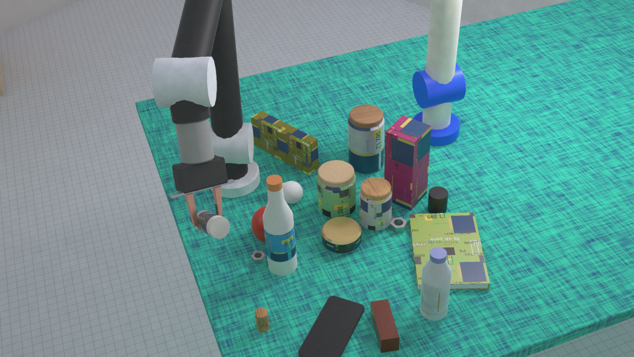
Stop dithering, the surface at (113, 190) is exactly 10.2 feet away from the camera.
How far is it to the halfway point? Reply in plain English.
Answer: It works out to 5.1 feet.
